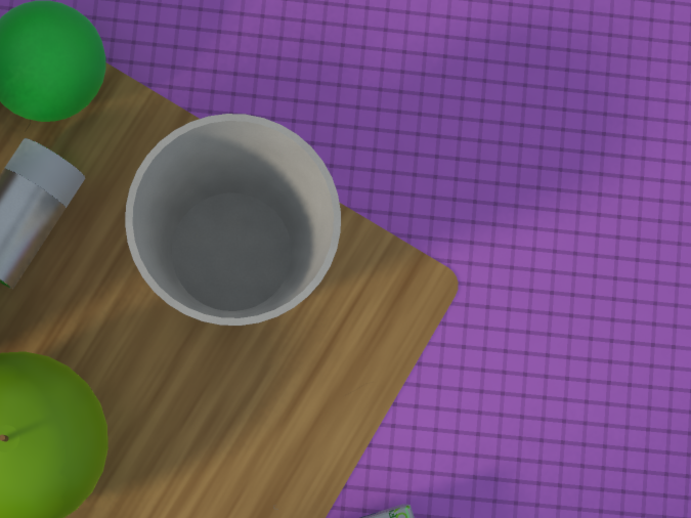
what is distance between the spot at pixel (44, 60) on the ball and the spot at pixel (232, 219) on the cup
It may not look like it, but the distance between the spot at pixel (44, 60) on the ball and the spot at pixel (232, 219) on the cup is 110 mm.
110 mm
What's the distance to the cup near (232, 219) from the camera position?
662 mm
